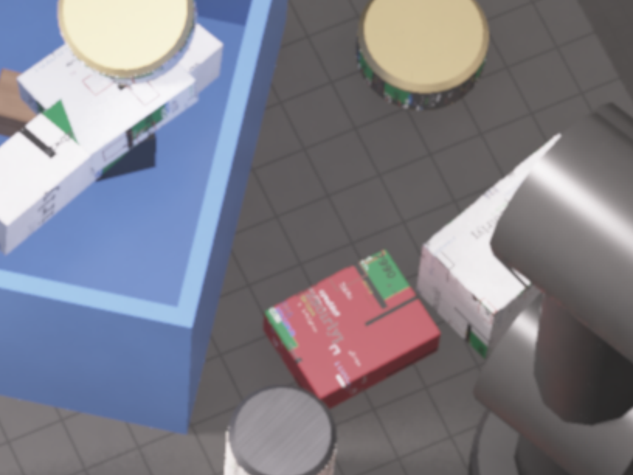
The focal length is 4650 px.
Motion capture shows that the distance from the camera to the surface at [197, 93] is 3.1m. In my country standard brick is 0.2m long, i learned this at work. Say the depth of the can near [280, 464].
2.86m

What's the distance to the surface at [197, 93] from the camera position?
3.1m

